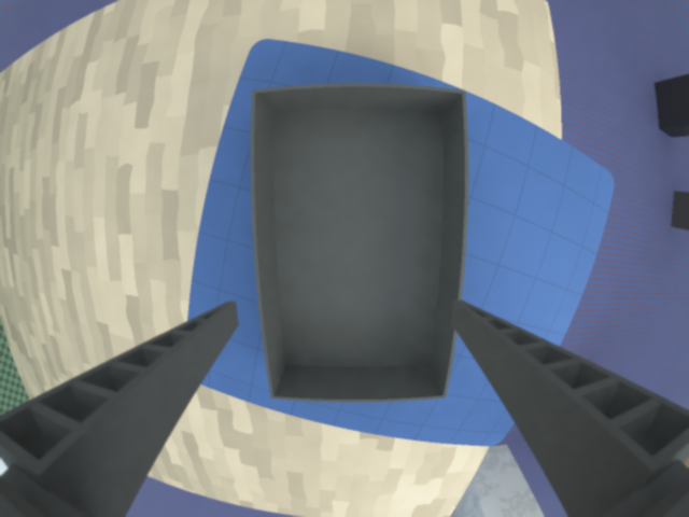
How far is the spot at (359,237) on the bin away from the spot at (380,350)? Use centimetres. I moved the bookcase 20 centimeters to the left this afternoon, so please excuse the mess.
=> 11 centimeters.
